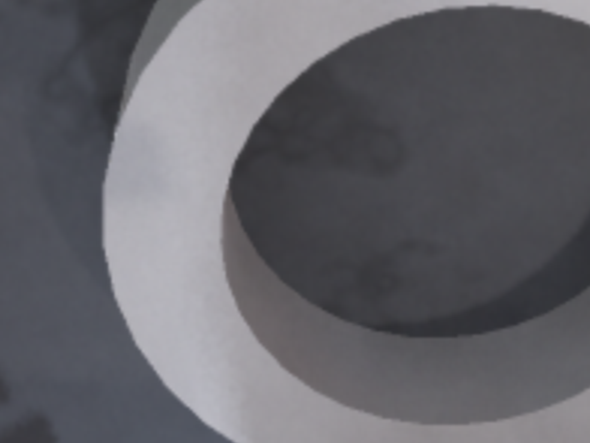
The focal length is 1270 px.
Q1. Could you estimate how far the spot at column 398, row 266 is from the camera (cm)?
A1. About 22.4 centimetres

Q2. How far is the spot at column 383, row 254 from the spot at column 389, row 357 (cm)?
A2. About 1.9 centimetres

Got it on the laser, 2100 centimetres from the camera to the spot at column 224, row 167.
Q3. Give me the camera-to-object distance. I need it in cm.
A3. Roughly 18.5 centimetres. The 2100 centimetres figure must have the wrong number or unit.

